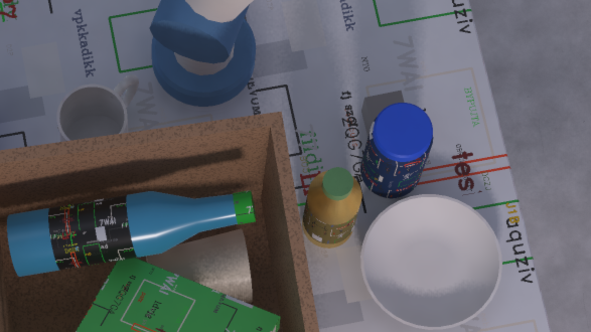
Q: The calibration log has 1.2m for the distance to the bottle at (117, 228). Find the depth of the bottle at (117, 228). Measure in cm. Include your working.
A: Depth = 120.0 cm (given)
Answer: 120.0 cm
